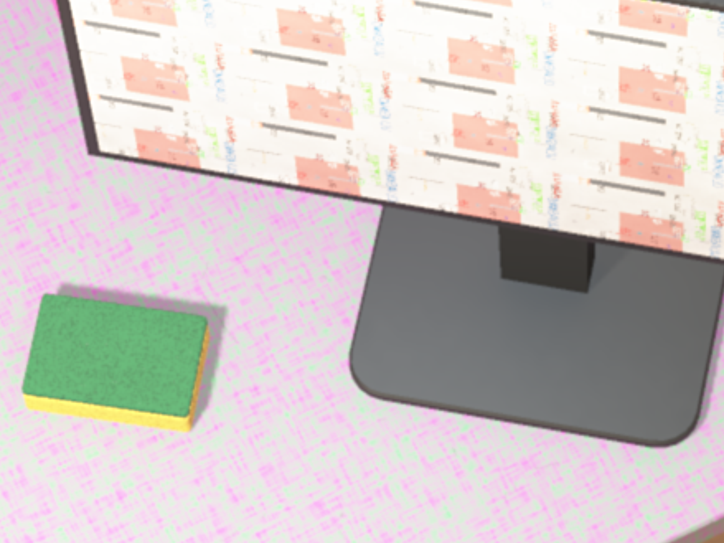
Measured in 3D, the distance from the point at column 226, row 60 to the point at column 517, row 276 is 0.31m.
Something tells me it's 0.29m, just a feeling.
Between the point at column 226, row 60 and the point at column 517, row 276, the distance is 0.31m.
